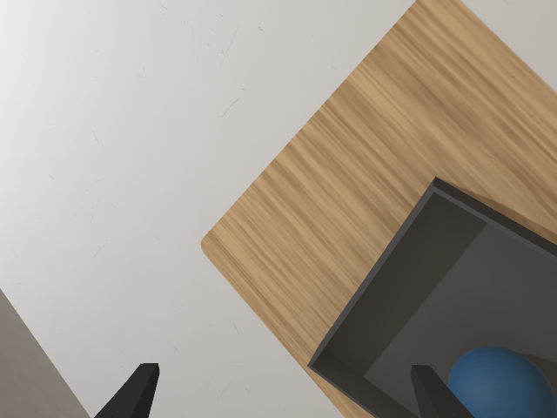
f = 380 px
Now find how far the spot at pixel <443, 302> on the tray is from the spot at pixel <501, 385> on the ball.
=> 2.4 inches
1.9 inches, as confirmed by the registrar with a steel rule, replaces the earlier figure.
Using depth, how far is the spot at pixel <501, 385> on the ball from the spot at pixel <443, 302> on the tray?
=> 1.9 inches
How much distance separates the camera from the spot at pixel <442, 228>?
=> 7.8 inches
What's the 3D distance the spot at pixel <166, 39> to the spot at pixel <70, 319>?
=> 10.7 inches
